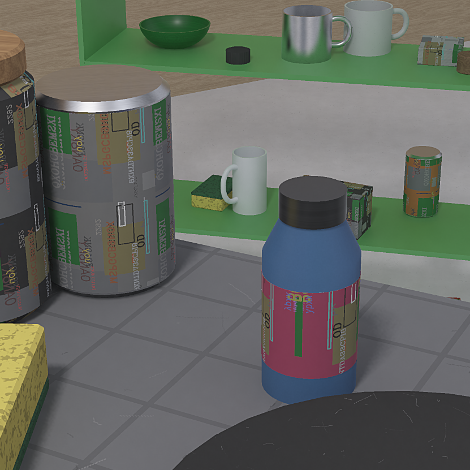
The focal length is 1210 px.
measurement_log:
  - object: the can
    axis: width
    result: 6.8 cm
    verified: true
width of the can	6.8 cm.
